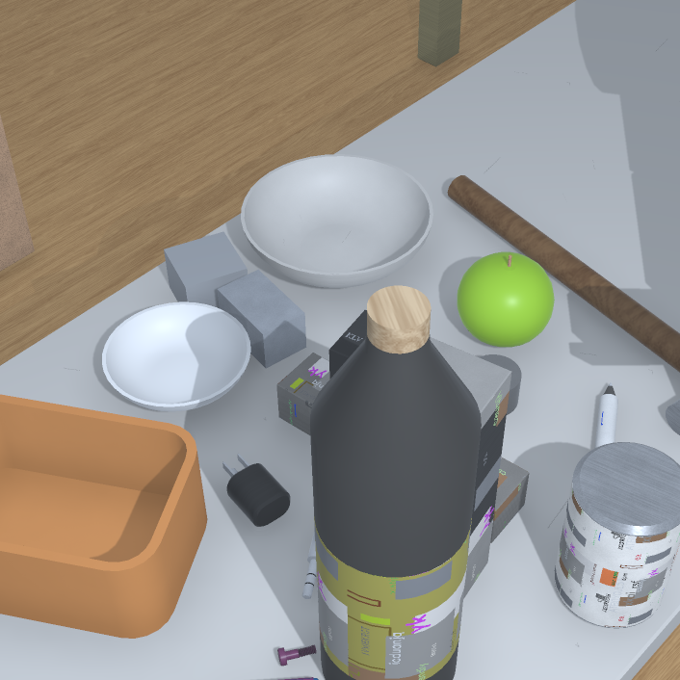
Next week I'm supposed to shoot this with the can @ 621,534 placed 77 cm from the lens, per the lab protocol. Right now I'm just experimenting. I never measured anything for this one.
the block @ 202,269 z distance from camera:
100.1 cm.
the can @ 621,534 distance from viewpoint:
72.8 cm.
